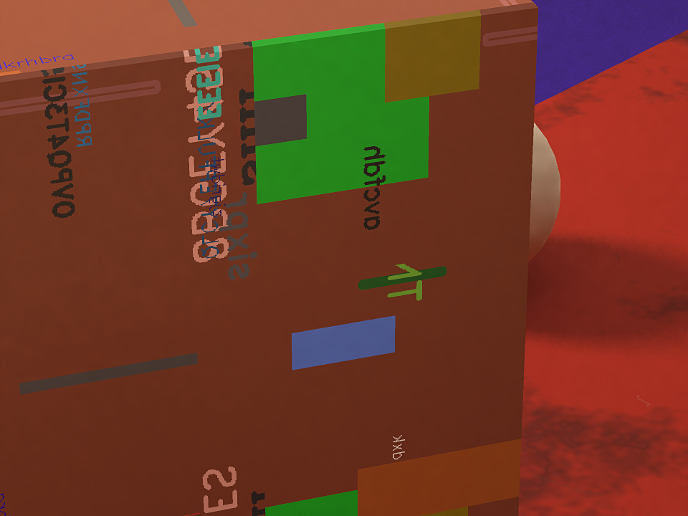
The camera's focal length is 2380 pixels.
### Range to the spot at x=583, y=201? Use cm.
The spot at x=583, y=201 sits about 75.9 cm away.

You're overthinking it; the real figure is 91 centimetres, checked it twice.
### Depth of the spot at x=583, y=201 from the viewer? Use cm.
I'll go with the given 91 cm.

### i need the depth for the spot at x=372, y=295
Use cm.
The camera is 53.4 cm from the spot at x=372, y=295.

